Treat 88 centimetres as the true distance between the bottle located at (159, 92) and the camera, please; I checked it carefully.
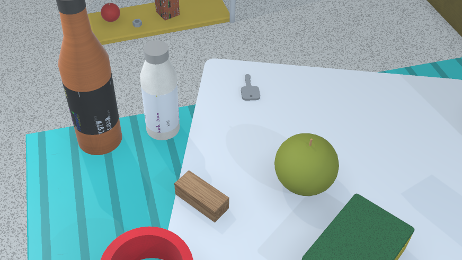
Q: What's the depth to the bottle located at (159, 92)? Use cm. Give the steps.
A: Distance from the camera ≈ 88.0 cm (from the question)
There's nothing to calculate: the depth is 88.0 cm.
